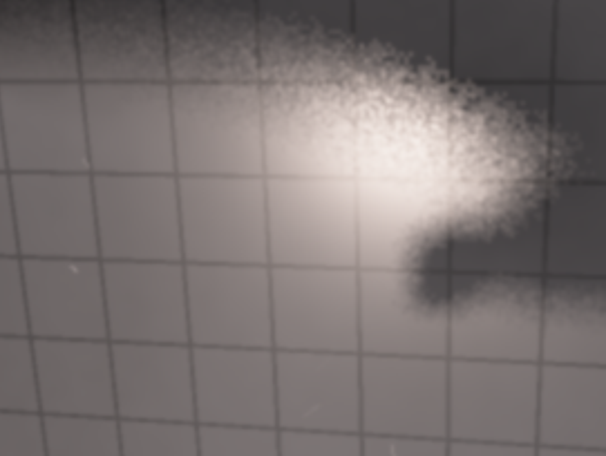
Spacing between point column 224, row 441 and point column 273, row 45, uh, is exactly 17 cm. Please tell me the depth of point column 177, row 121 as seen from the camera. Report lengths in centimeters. 29.7
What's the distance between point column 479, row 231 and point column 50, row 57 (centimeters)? 18.2
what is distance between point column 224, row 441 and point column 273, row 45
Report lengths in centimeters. 17
